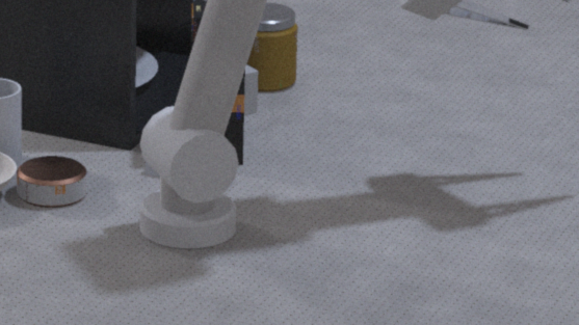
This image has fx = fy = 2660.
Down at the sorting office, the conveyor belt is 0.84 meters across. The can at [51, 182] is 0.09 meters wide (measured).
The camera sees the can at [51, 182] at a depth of 3.43 meters.
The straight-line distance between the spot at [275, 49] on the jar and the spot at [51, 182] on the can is 0.51 meters.
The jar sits 3.79 meters from the camera.
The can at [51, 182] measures 0.09 meters across.
